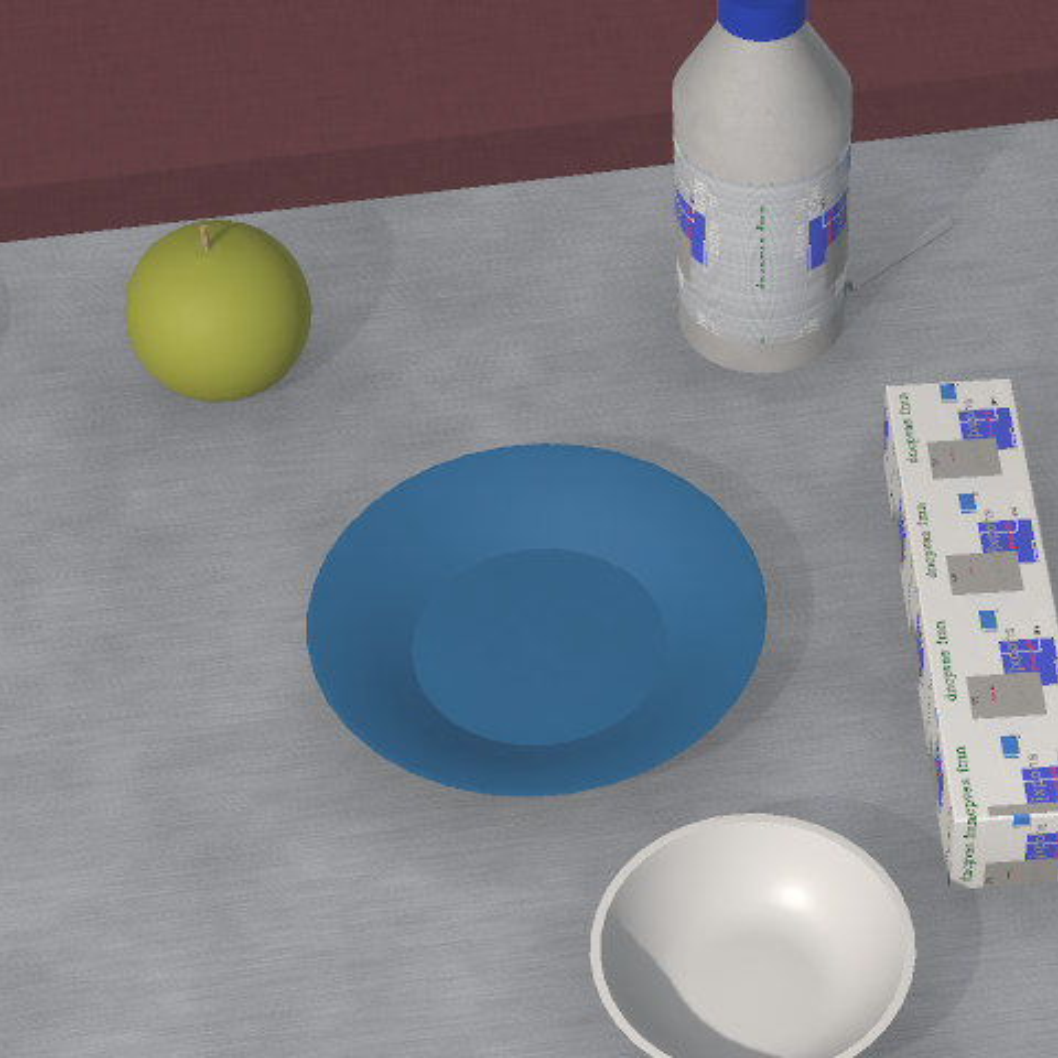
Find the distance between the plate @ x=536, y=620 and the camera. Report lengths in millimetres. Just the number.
1023
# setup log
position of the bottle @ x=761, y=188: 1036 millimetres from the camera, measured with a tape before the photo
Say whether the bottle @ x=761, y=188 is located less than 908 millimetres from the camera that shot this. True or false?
False
